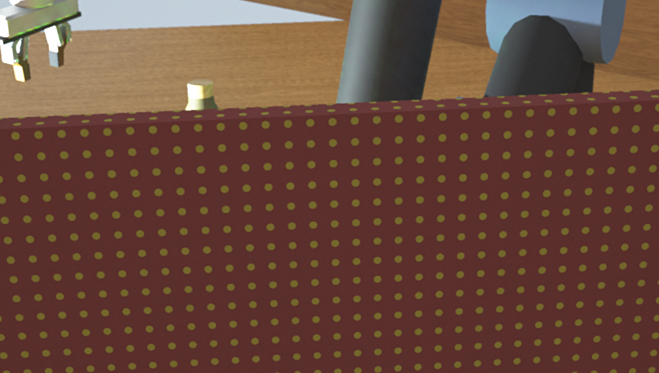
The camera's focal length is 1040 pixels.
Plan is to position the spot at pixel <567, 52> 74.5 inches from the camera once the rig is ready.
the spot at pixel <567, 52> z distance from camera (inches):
34.1
